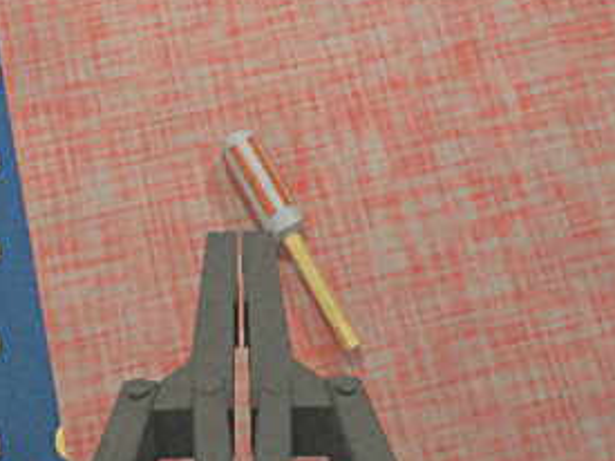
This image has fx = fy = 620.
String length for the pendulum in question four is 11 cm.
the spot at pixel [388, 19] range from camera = 28 cm.
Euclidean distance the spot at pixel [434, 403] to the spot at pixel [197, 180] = 13 cm.
